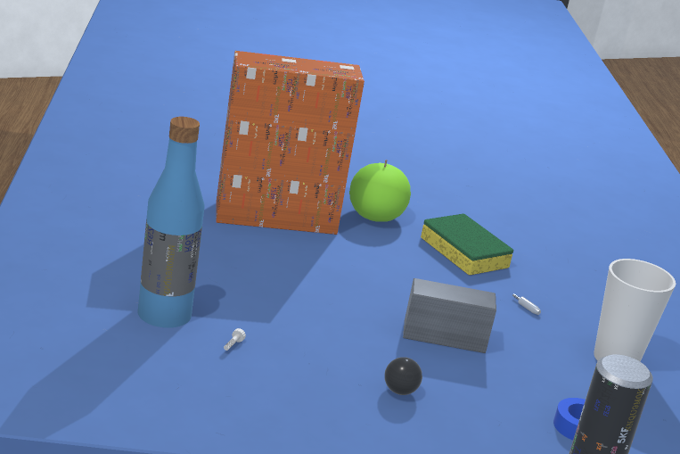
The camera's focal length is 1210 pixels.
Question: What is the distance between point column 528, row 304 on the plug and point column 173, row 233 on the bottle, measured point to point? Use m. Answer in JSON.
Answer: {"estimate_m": 0.47}

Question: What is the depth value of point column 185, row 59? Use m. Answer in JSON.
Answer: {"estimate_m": 2.1}

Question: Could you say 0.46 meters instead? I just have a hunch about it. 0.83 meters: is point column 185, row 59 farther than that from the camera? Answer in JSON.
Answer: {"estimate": true}

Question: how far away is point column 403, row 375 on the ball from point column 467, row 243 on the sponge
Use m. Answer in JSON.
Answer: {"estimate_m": 0.35}

